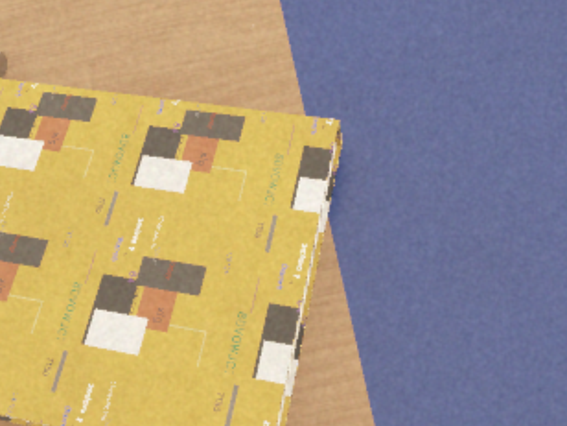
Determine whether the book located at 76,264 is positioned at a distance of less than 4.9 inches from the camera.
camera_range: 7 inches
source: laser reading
No.

